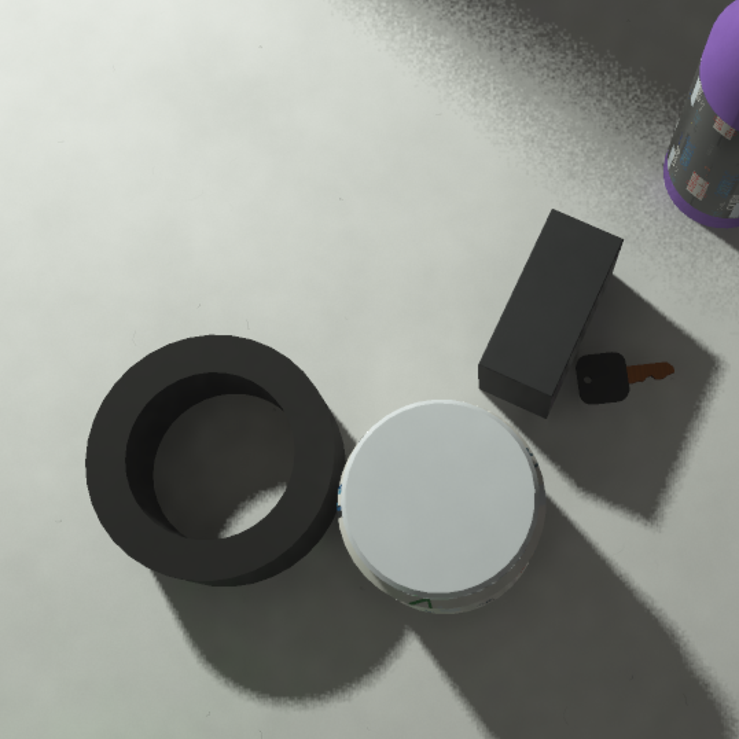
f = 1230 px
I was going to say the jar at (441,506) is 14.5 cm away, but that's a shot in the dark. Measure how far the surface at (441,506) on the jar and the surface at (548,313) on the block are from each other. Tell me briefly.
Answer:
The distance is about 11.2 cm.
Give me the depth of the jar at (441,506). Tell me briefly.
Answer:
Around 50 cm.
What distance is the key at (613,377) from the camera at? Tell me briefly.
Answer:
Around 59.8 cm.
